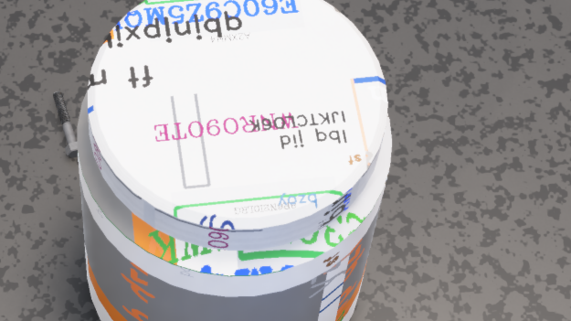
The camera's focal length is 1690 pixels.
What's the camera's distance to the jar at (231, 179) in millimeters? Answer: 406
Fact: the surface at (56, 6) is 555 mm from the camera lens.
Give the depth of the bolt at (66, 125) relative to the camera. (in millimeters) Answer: 528
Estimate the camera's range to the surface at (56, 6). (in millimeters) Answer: 555
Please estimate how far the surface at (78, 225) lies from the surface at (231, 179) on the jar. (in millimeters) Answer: 116
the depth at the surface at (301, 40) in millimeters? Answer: 433
